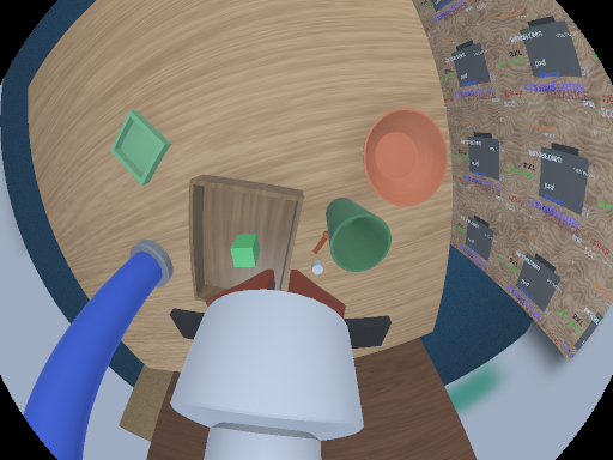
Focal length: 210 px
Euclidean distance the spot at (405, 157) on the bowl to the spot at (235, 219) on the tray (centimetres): 25.5
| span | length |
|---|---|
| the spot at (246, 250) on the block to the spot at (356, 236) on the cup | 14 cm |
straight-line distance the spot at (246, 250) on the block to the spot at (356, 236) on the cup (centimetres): 14
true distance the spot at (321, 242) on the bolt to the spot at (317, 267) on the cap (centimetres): 4
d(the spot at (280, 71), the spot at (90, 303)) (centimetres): 36.9
